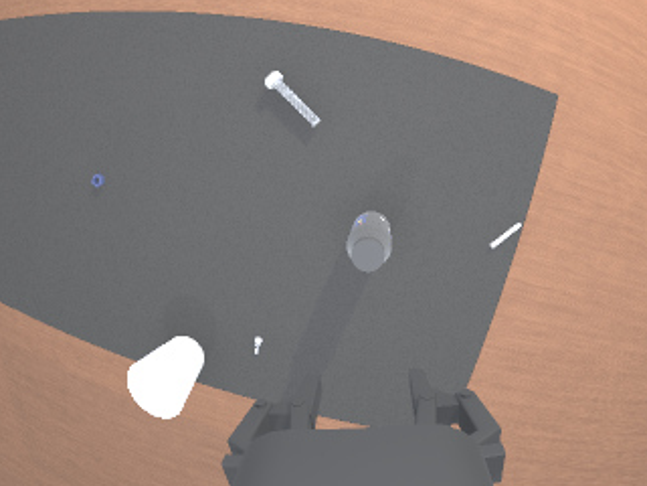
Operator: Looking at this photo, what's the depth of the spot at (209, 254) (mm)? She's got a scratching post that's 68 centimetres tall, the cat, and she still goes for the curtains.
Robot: 514mm
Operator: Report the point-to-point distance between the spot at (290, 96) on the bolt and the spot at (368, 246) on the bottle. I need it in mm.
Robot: 208mm
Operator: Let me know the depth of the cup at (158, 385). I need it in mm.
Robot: 509mm
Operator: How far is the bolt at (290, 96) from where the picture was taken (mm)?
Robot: 443mm
